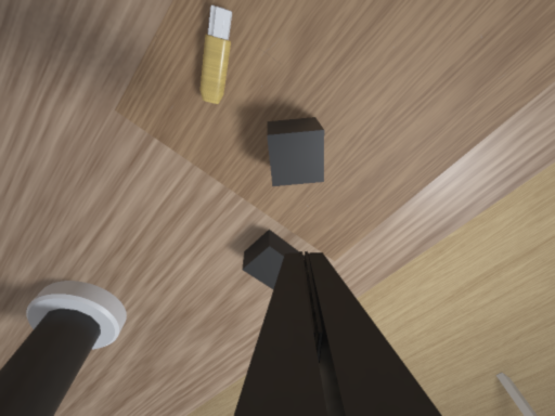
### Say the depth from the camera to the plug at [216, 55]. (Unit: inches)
about 6.7 in

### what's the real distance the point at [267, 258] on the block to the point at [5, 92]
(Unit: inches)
about 8.8 in

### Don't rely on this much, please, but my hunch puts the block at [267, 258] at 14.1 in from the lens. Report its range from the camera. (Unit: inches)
about 9.4 in

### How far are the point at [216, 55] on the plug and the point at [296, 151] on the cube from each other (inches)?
about 3 in

